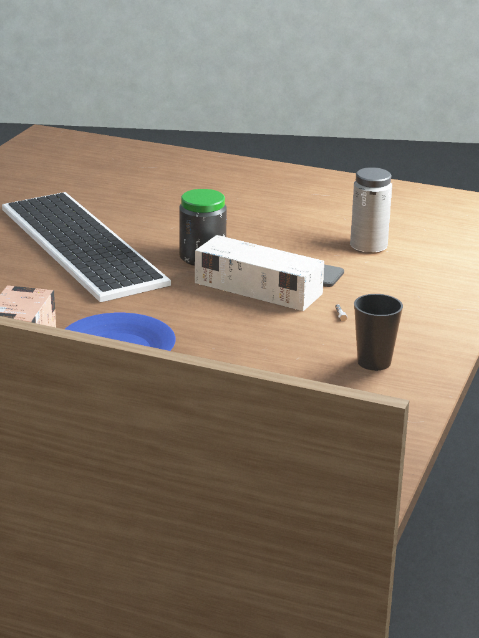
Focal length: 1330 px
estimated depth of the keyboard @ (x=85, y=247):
2.31 m
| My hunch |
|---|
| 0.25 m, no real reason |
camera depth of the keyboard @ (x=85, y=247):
2.31 m
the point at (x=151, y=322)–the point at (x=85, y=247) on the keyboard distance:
0.3 m
